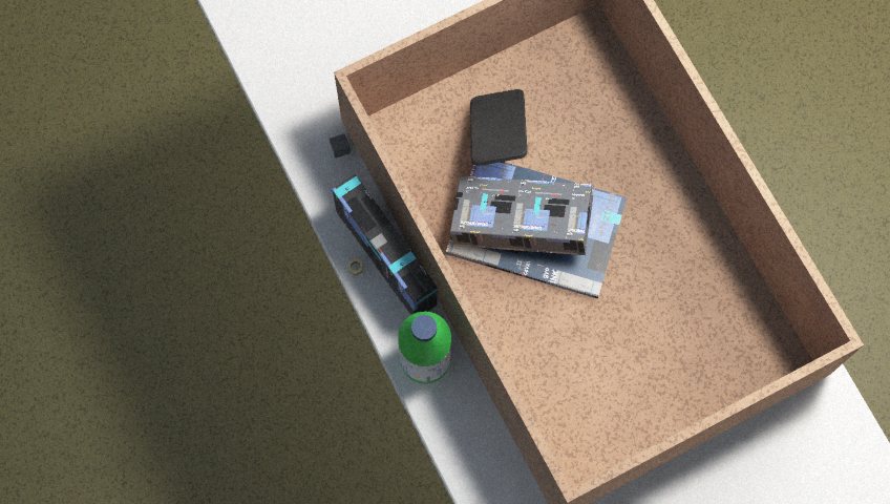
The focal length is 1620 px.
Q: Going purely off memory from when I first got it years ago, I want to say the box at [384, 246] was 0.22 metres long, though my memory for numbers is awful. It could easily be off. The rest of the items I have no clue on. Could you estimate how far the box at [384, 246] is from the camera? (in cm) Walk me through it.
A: Physical size ≈ 19.5 cm
Endpoints: (339, 184), (429, 308)
Apparent size = √((429 − 339)² + (308 − 184)²) = 153 px
Depth = focal length × physical size / apparent size = 1620 × 19.5 / 153 = 206.5 cm
